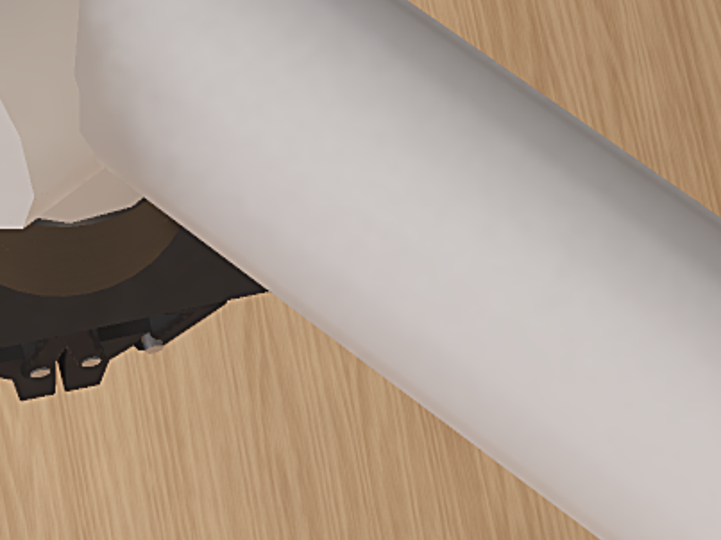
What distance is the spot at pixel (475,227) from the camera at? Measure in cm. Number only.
98.2

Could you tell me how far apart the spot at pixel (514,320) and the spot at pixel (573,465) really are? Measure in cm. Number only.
2.8

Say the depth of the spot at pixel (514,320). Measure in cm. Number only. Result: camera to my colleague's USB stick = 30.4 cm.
97.3

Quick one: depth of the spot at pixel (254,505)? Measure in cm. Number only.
168.8

